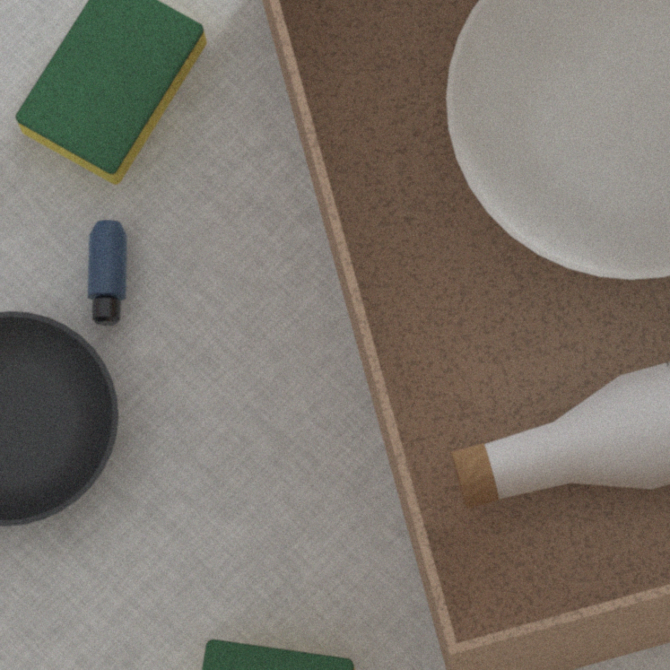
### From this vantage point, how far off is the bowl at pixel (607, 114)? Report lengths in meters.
1.9 m.

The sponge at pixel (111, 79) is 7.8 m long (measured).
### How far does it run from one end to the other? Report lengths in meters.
It looks closer to 0.1 m, so I'd double-check that 7.8 m.

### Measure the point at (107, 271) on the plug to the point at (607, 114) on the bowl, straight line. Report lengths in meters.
0.3 m.

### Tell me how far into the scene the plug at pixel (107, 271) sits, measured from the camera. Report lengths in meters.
1.9 m.

